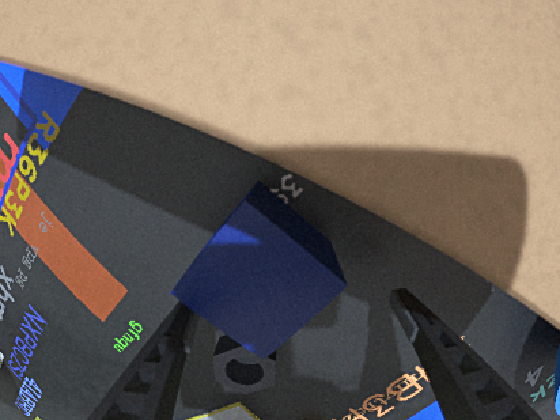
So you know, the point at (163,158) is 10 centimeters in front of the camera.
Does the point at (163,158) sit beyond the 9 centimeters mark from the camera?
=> yes
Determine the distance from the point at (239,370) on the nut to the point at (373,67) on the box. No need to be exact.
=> around 13 centimeters
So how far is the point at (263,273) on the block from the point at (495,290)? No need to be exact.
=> around 11 centimeters
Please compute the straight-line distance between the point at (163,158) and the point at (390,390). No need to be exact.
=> around 15 centimeters
